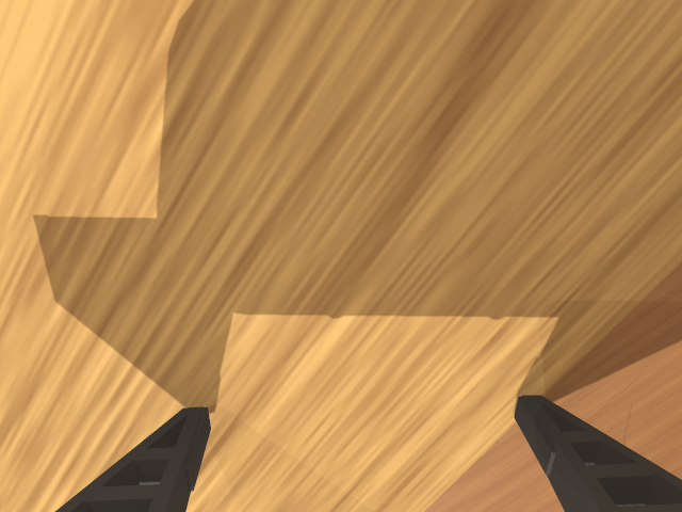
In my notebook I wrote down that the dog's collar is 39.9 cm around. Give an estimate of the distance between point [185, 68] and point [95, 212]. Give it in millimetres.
about 33 mm
